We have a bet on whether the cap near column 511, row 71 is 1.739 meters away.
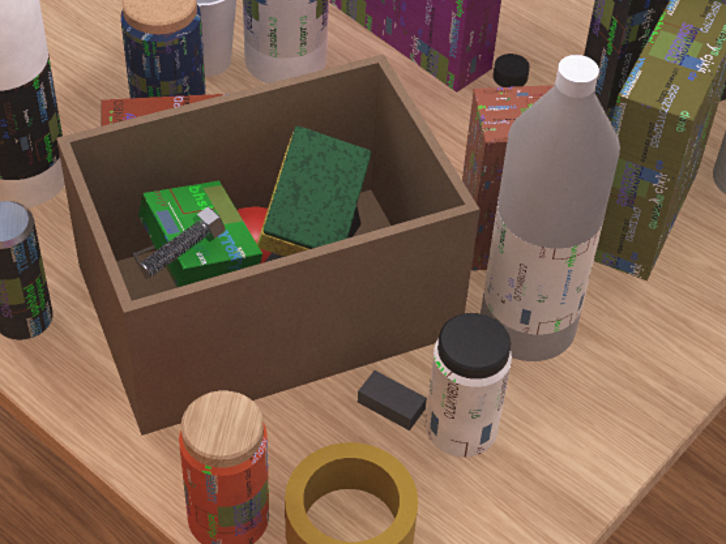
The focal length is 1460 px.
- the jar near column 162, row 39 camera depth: 1.365 meters
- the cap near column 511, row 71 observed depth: 1.518 meters
